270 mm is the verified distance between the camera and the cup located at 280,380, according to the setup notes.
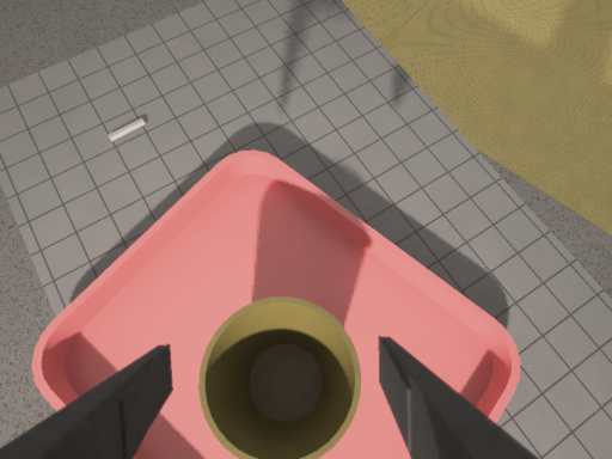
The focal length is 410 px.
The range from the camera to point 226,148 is 342 mm.
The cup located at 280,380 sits 270 mm from the camera.
